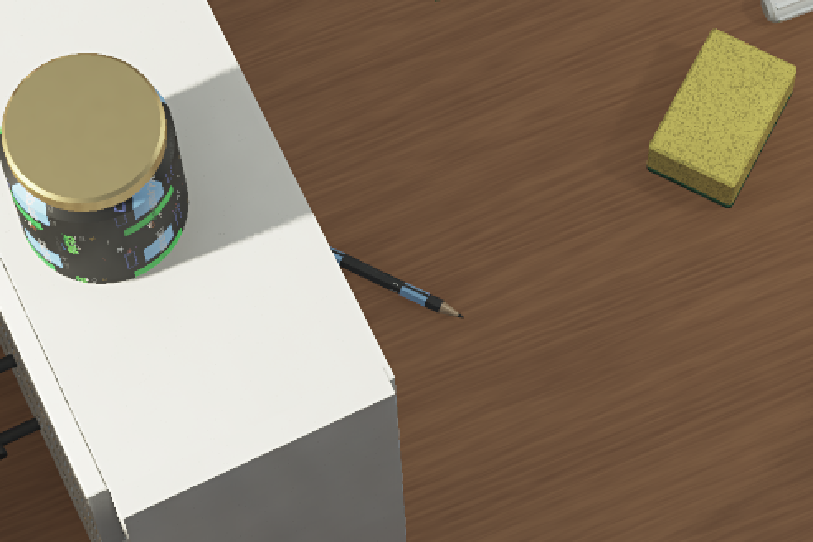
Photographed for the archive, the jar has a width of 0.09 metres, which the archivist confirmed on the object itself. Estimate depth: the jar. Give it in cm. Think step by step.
Physical span ~ 9.0 cm, as given
Edge pixels: (11, 195), (176, 140)
Span in the image = sqrt((176 - 11)**2 + (195 - 140)**2) = 174 px
Focal length ~ 3600 px
Depth = focal length * physical span / span in the image = 3600 * 9.0 / 174 = 186.2 cm
